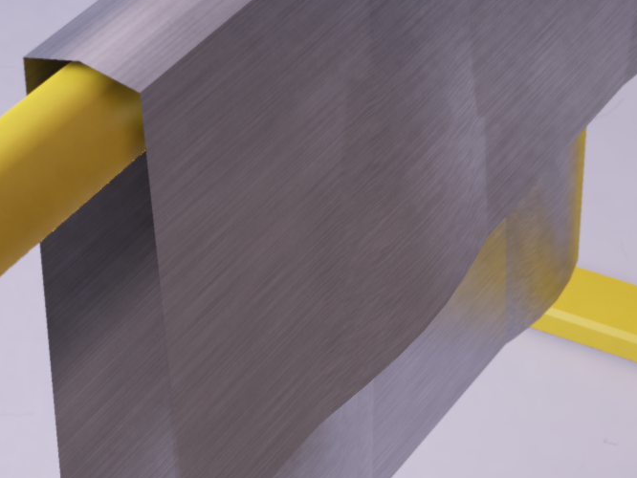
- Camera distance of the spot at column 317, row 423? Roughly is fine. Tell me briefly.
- Roughly 44 cm.
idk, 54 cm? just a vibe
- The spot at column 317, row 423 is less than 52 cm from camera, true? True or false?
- true
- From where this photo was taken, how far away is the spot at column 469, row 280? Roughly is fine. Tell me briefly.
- Around 58 cm.
